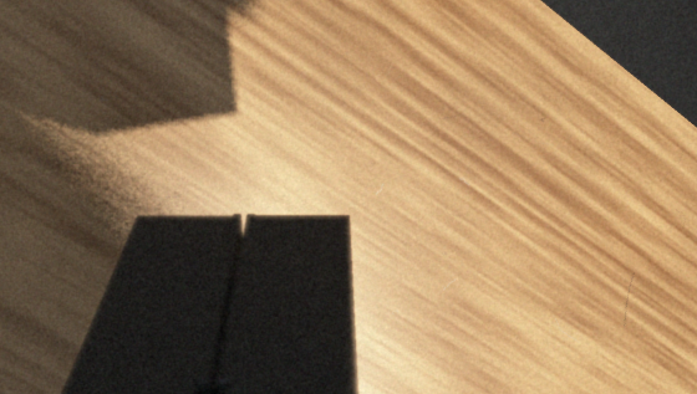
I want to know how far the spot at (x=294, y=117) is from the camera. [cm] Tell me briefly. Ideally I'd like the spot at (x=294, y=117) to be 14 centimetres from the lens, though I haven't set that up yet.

Roughly 15.8 centimetres.

